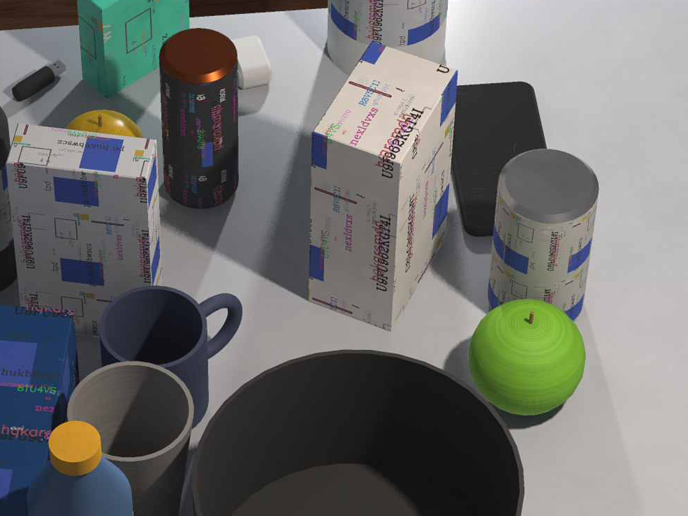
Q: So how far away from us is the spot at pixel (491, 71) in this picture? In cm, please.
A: Its depth is about 206 cm.
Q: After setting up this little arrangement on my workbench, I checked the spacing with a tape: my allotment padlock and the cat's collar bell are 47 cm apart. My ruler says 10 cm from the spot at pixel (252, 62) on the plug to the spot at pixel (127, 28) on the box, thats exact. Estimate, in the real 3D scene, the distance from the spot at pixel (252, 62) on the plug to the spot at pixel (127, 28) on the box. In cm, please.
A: 10 cm, going by the figure you gave.
